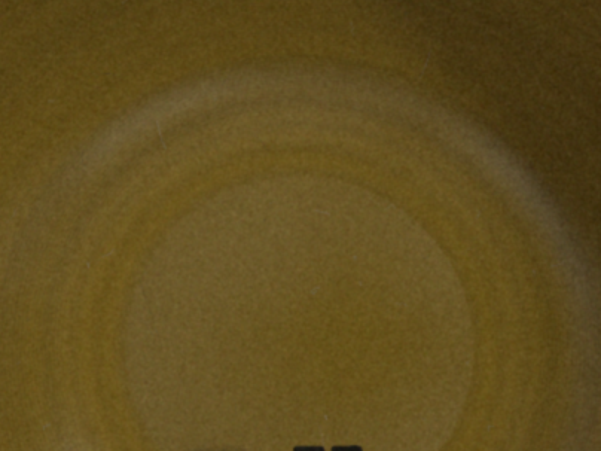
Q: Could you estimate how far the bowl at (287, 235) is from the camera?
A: Approximately 147 millimeters
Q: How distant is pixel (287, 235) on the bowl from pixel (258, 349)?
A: Approximately 18 millimeters
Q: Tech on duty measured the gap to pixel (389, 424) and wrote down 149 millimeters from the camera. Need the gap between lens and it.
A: 149 millimeters
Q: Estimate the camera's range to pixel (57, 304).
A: Approximately 148 millimeters
